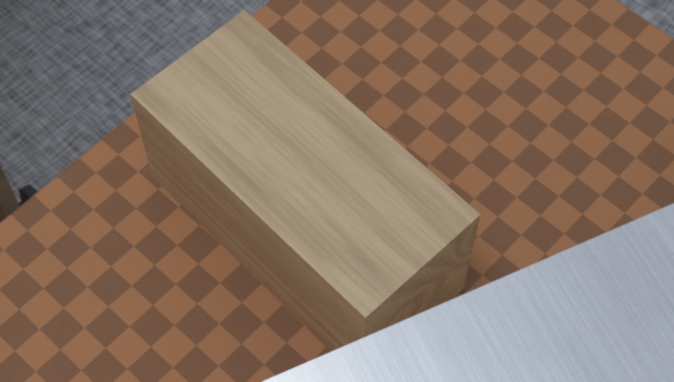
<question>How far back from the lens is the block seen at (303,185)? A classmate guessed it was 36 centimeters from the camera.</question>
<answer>43.4 centimeters.</answer>
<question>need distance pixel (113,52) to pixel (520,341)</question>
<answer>About 150.9 centimeters apart.</answer>
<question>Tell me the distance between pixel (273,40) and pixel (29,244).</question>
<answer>approx 13.3 centimeters</answer>
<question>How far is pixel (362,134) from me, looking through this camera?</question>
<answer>That's 44.5 centimeters.</answer>
